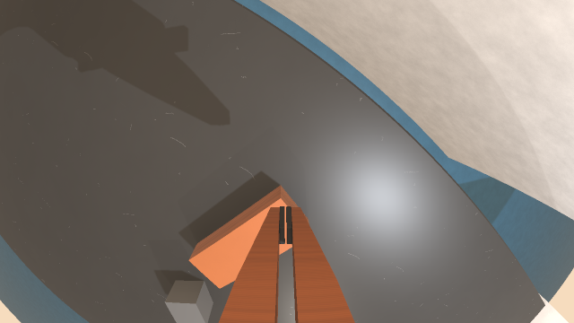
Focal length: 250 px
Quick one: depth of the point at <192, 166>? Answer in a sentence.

The depth of the point at <192, 166> is 198 mm.

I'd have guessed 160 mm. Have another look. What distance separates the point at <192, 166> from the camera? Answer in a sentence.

Measured from the camera, the point at <192, 166> is 198 mm away.

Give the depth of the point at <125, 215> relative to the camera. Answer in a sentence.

The z-distance from the camera to the point at <125, 215> is 209 mm.

